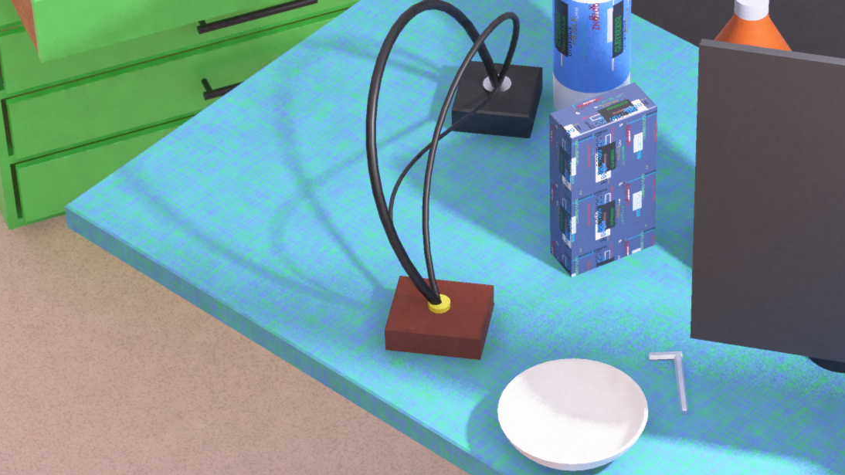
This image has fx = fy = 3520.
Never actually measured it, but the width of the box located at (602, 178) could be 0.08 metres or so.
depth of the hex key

Roughly 3.18 metres

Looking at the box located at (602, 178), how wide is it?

Roughly 0.1 metres

